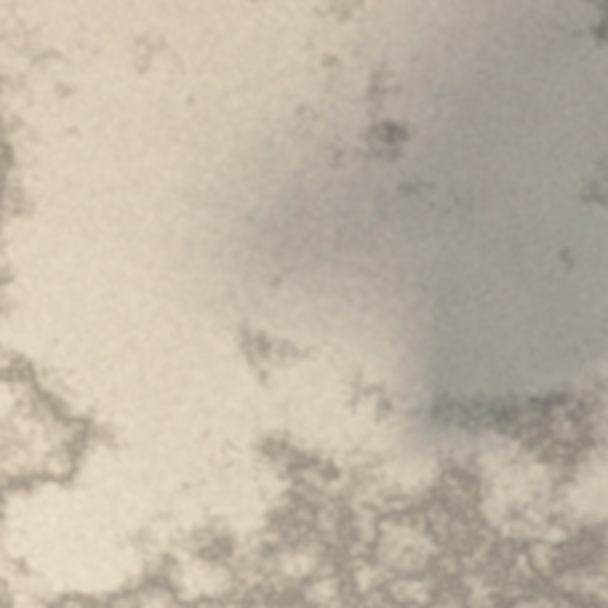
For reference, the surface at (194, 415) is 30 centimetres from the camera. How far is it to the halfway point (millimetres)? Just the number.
150
